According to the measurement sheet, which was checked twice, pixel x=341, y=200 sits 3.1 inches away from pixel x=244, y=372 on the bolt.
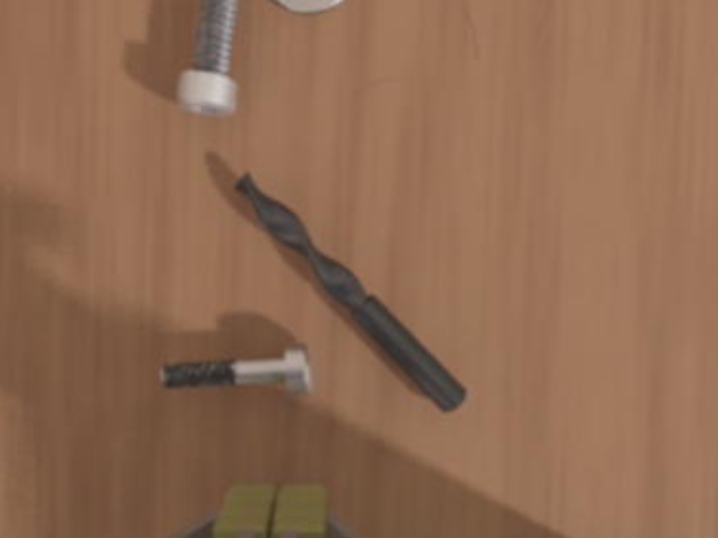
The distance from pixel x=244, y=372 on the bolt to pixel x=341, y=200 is 3.1 inches.
